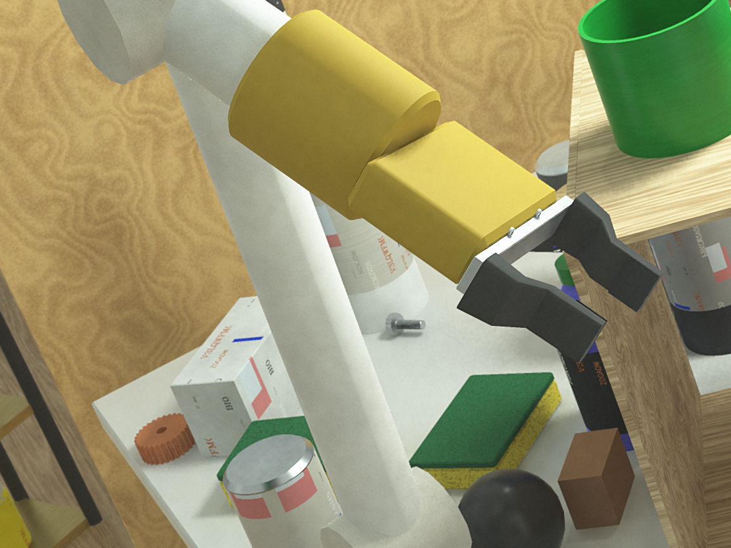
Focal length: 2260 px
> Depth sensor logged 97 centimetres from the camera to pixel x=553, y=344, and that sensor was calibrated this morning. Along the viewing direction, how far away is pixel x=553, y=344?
The depth is 97 centimetres.
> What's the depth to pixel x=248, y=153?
125.1 centimetres.
